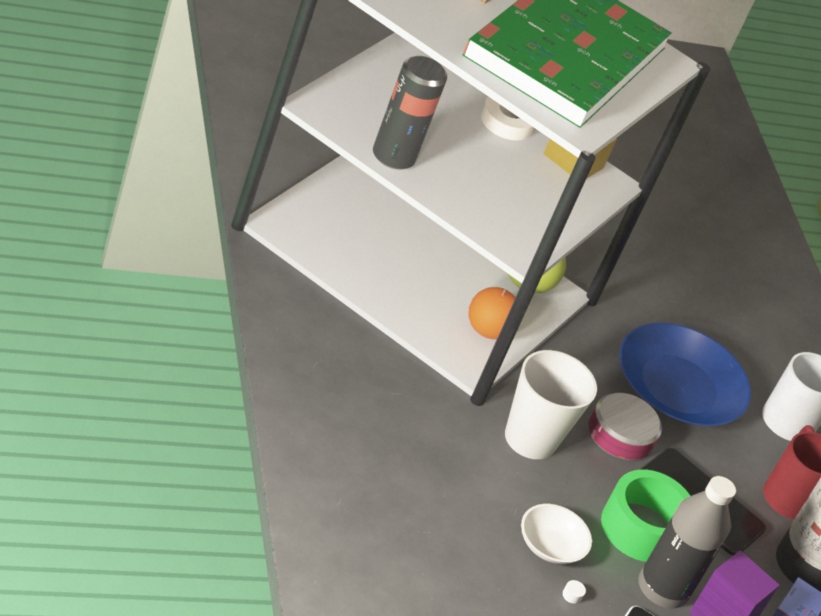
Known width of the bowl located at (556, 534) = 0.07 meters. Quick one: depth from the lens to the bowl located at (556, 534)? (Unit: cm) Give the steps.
Actual size = 7.0 cm (your figure)
Edges: (522, 534), (590, 534)
Apparent size = 590 - 522 = 68 px
Focal length ~ 2040 px
Depth = focal length * actual size / apparent size = 2040 * 7.0 / 68 = 210.0 cm
